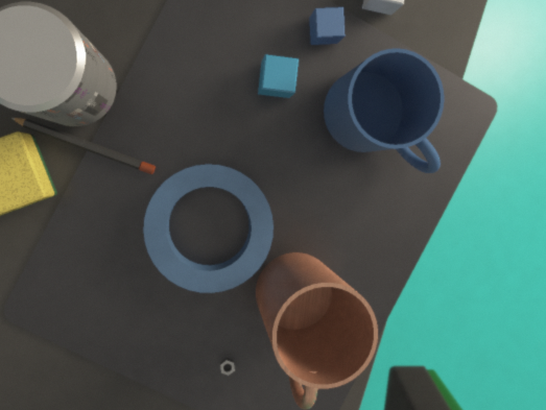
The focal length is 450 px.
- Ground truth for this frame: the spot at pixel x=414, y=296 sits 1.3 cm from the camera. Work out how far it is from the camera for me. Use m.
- Roughly 1.334 m. The 1.3 cm figure must have the wrong number or unit.
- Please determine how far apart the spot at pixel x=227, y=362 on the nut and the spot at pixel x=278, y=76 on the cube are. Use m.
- 0.27 m.
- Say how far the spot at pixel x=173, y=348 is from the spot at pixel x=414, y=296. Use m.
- 1.048 m.
